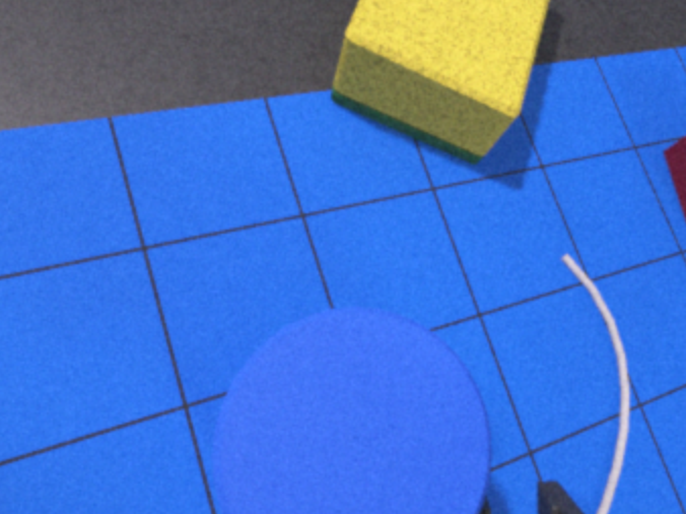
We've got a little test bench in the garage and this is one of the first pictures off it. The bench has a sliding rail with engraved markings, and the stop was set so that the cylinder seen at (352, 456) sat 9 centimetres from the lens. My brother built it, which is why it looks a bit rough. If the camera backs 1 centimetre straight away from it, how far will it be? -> 10 centimetres
